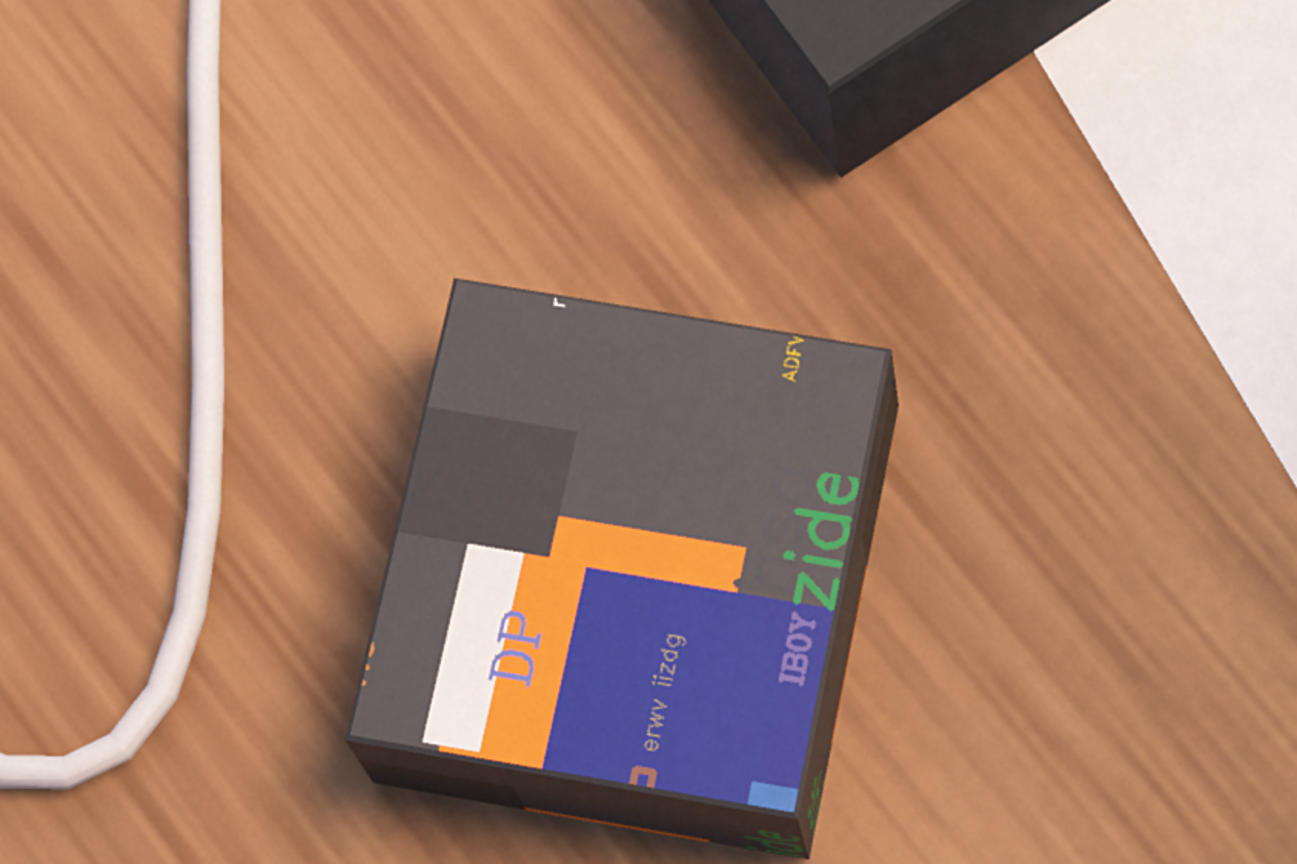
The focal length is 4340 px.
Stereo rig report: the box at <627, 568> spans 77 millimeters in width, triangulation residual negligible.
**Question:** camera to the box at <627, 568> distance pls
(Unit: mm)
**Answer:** 708 millimeters

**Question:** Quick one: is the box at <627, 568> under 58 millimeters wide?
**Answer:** no

